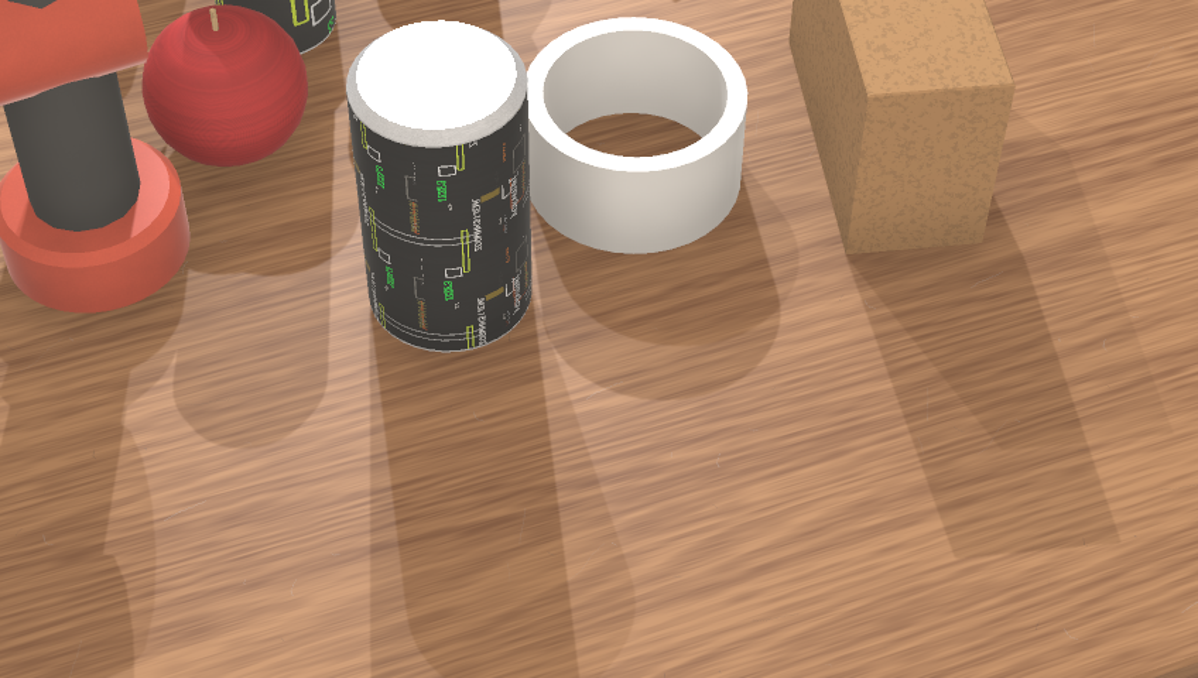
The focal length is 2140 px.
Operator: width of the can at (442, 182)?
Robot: 6.4 cm
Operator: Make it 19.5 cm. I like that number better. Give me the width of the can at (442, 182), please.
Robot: 6.4 cm
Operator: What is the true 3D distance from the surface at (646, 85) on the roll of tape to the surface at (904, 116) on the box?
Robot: 14.1 cm
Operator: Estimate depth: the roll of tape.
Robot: 92.7 cm
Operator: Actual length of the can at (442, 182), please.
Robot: 13.1 cm
